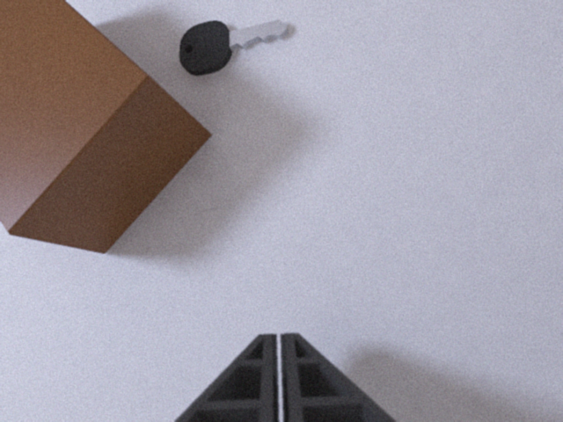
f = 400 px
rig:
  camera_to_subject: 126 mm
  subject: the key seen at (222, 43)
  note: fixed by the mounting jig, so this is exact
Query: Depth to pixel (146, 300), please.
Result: 115 mm
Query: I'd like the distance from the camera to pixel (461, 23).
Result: 108 mm
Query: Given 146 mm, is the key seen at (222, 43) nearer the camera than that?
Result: Yep
